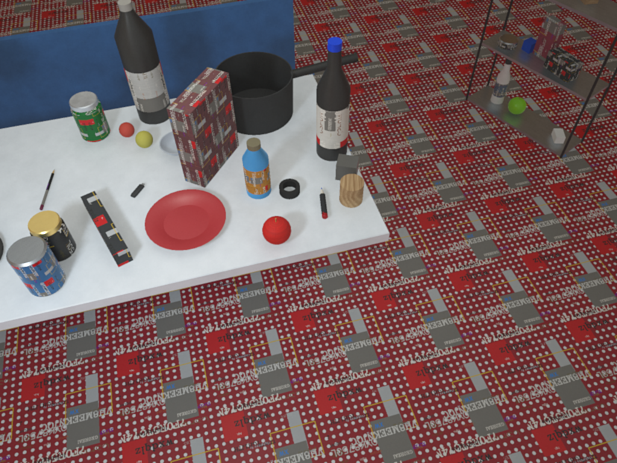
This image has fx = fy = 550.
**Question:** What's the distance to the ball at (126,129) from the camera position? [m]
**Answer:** 1.37 m

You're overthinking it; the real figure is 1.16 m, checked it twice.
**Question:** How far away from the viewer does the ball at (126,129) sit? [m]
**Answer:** 1.16 m

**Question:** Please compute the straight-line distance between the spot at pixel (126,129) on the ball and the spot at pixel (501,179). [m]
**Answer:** 1.4 m

